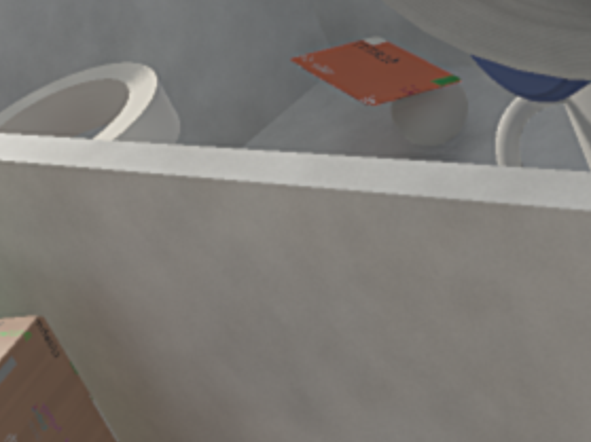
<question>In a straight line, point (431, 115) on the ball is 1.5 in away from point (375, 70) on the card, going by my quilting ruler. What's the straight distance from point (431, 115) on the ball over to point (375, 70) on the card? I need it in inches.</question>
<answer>1.5 in</answer>
